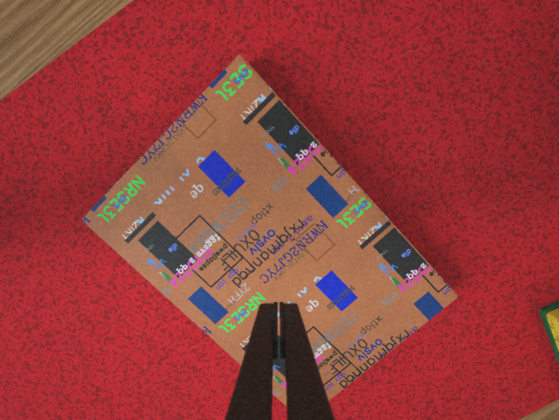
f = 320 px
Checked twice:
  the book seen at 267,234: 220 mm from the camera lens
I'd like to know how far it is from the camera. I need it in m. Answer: No need to estimate: it's 0.22 m.
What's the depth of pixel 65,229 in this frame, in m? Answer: That's 0.246 m.
